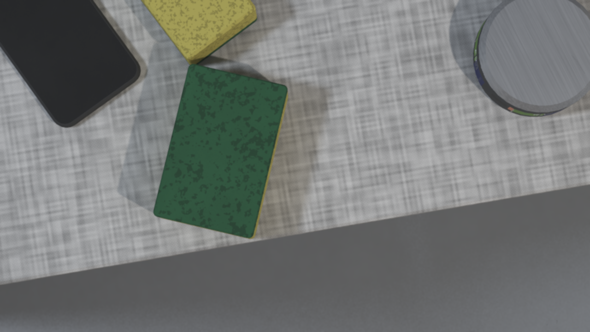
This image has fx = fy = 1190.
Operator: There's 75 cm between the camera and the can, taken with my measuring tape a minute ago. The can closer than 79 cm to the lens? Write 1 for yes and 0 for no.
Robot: 1
